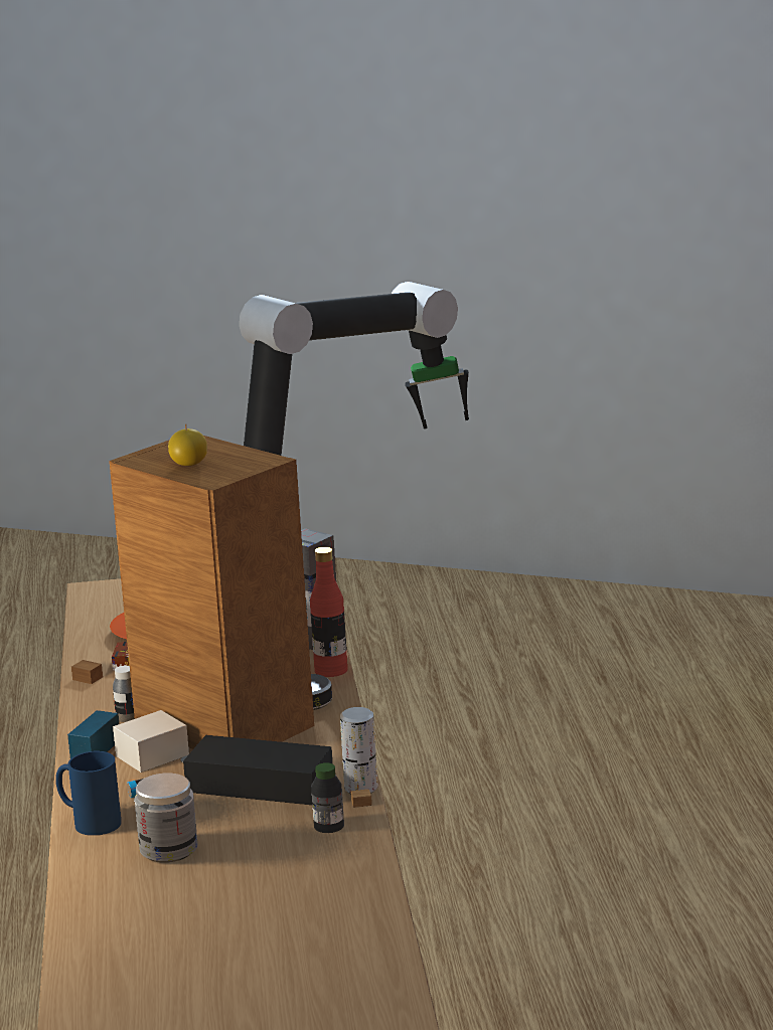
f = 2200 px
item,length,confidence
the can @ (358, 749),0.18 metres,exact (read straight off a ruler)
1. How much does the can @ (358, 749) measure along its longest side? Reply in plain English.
The overall length of the can @ (358, 749) works out to 0.18 metres.
